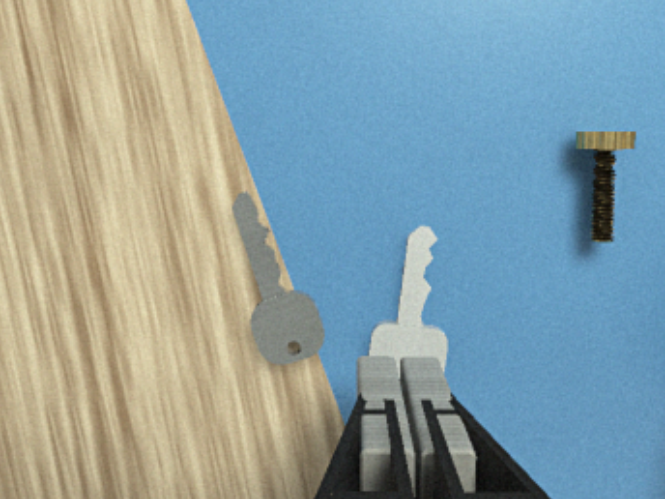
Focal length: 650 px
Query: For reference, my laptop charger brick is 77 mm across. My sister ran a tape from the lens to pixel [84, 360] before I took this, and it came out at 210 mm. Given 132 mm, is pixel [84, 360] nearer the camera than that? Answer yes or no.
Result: no
